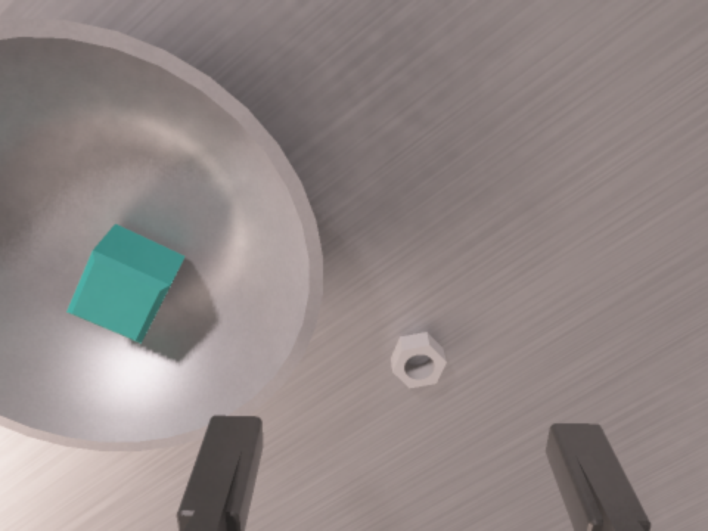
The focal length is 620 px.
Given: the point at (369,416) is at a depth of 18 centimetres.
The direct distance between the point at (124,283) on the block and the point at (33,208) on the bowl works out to 3.2 centimetres.
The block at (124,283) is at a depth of 13.5 centimetres.
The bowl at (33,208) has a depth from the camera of 14.5 centimetres.
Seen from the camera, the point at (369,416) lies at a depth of 18 centimetres.
